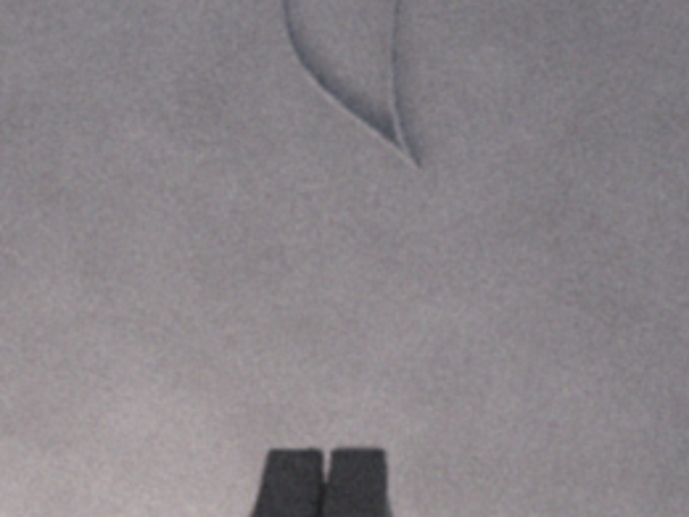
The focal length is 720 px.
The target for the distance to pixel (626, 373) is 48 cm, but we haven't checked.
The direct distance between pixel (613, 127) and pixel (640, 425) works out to 16 cm.
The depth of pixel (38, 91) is 30 cm.
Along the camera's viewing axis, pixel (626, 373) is 35 cm out.
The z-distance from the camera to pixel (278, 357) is 36 cm.
